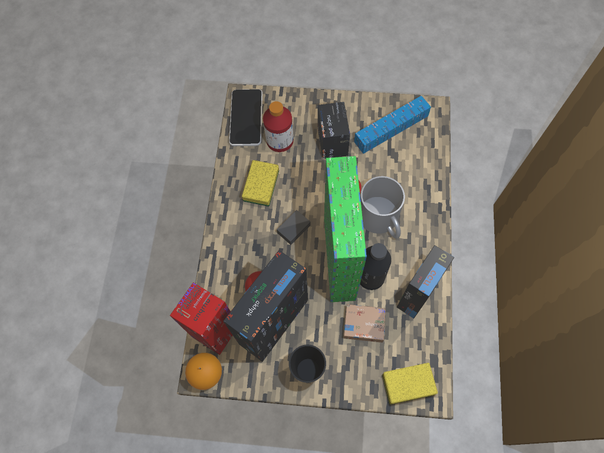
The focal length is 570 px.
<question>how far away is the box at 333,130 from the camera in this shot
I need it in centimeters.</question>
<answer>124.9 centimeters</answer>
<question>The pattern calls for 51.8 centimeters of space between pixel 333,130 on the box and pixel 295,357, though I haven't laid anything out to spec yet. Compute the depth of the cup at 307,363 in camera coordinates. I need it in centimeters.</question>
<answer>115.2 centimeters</answer>
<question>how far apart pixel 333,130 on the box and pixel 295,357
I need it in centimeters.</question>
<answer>49.6 centimeters</answer>
